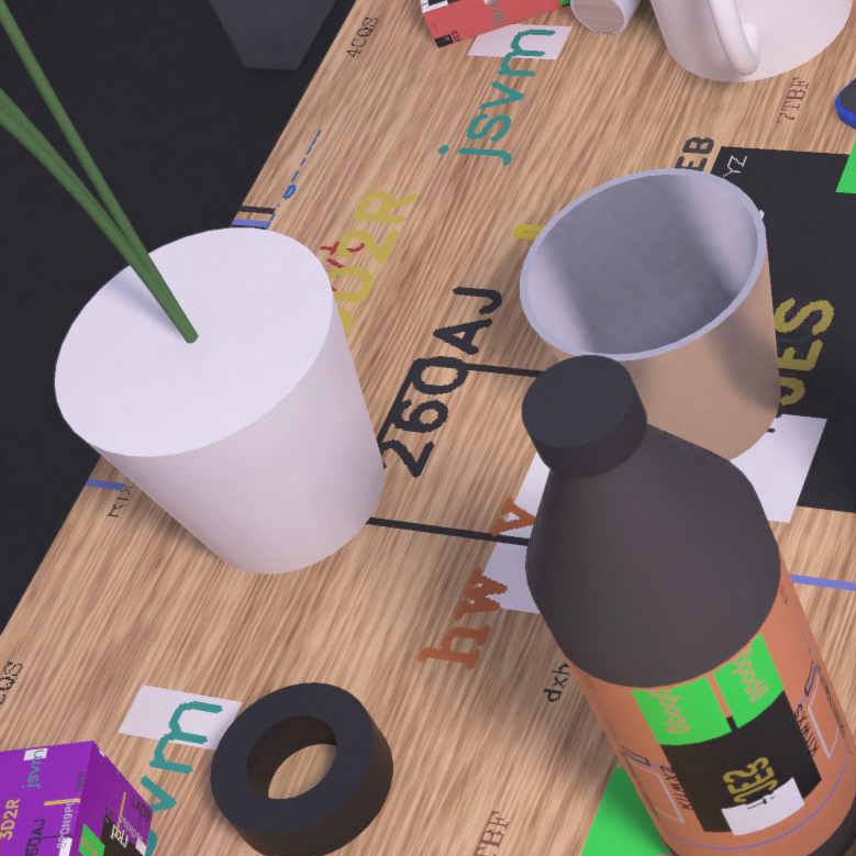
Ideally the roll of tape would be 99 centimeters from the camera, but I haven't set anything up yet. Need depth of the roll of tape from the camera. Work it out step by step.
Actual span: about 5.7 cm
Edges: (230, 823), (372, 721)
Apparent span = sqrt((372 - 230)^2 + (823 - 721)^2) = 175 px
Focal length: about 2410 px
Depth = focal length * actual span / apparent span = 2410 * 5.7 / 175 = 78.5 cm
